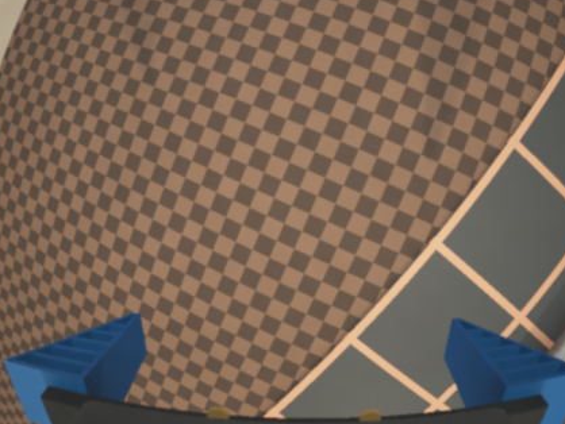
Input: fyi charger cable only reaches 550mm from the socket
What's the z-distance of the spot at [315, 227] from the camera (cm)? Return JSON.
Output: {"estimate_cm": 17.3}
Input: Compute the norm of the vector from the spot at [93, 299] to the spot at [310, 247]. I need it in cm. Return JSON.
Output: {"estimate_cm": 12.2}
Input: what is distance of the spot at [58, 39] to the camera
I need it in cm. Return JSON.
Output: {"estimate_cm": 19}
